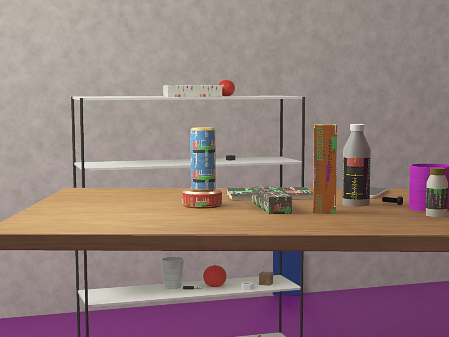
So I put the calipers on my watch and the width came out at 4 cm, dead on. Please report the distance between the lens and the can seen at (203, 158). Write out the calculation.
True size: about 5.1 cm
Endpoints: (191, 159), (215, 159)
Apparent size = 215 - 191 = 24 px
Focal length: about 870 px
Distance from the camera = focal length * true size / apparent size = 870 * 5.1 / 24 = 184.9 cm
